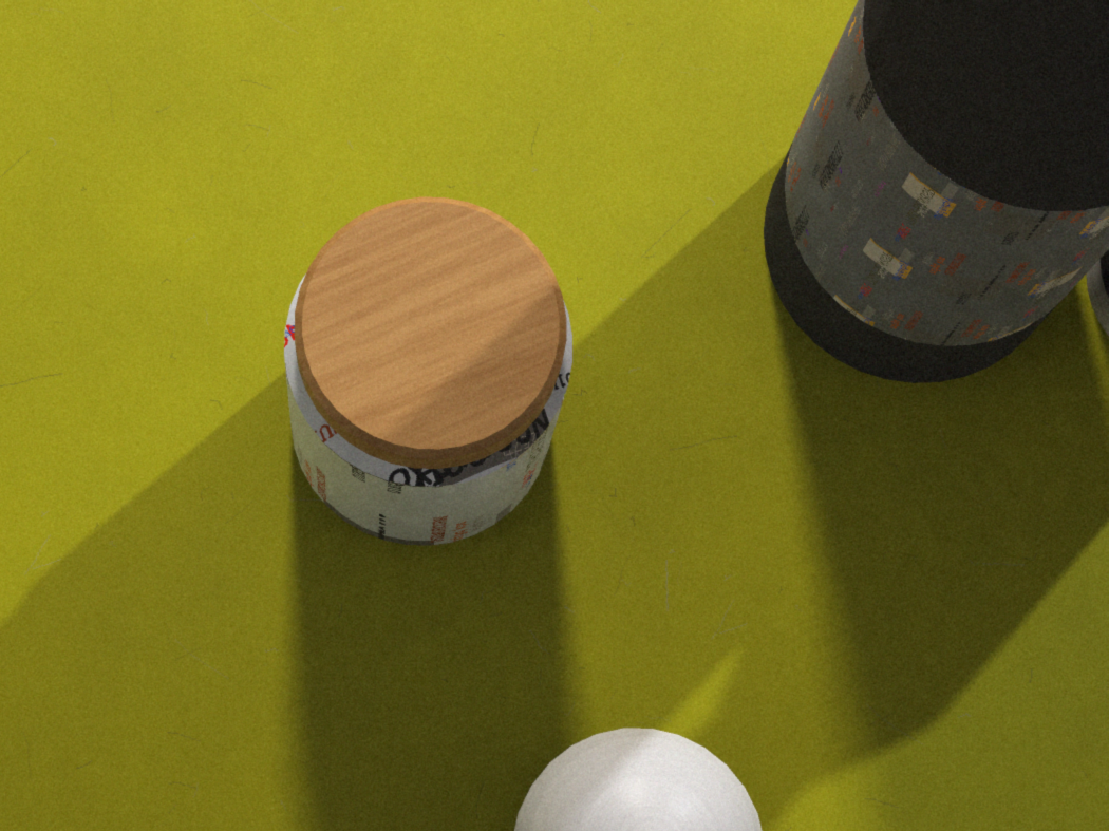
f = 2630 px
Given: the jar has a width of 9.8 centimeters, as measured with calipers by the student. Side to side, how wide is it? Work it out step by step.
Actual span = 9.8 cm, as given
There's nothing to calculate: the width is 9.8 cm.
